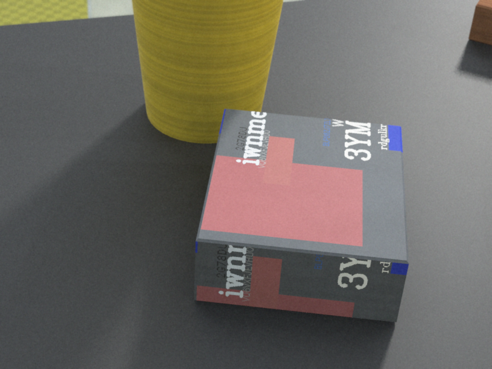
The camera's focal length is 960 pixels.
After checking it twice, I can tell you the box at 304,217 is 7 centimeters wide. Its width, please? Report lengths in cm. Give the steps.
Physical span ~ 7.0 cm, as given
So the width is 7.0 cm.
